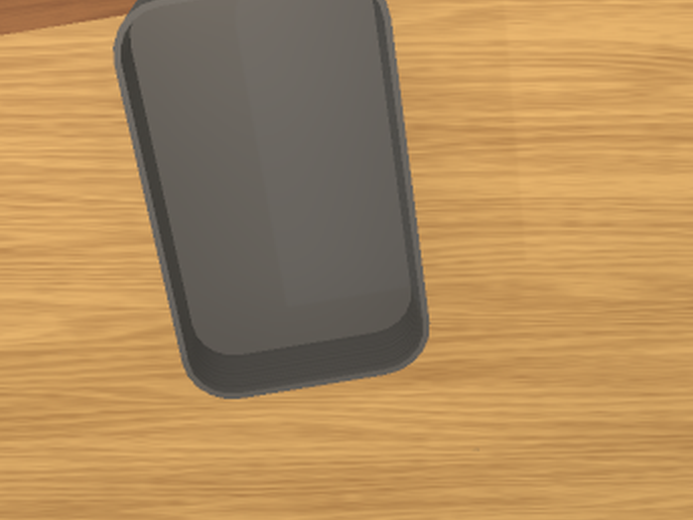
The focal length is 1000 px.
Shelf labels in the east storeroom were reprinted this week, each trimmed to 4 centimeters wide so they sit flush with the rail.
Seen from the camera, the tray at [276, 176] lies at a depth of 38 centimeters.
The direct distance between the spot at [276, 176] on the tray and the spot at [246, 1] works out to 7 centimeters.
